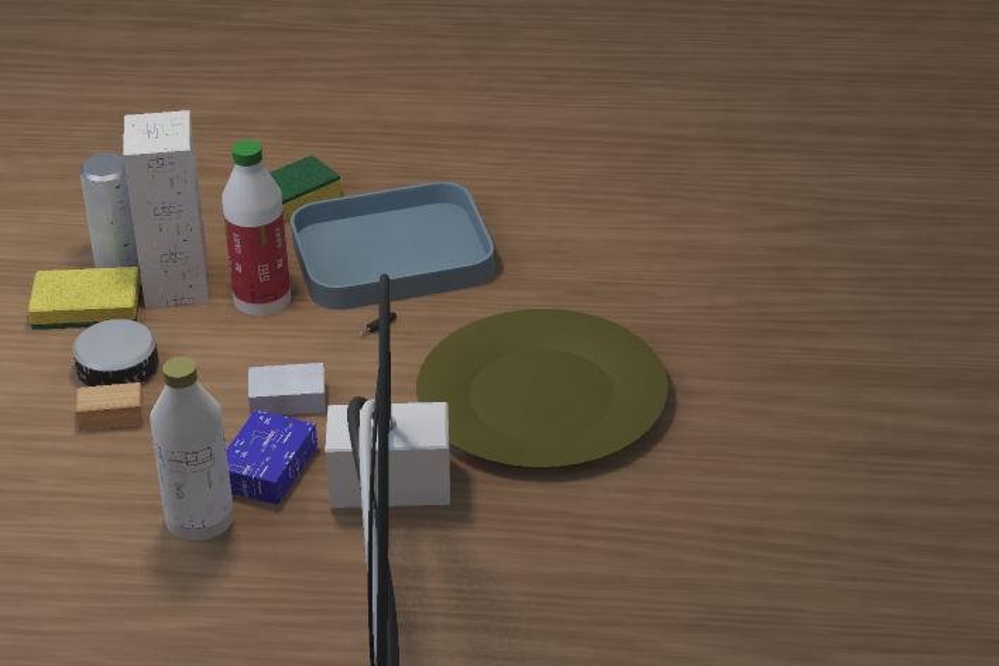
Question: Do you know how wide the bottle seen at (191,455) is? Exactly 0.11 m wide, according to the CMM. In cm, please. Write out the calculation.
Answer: True size = 11.0 cm (given)
No estimate is needed, so the answer is 11.0 cm.
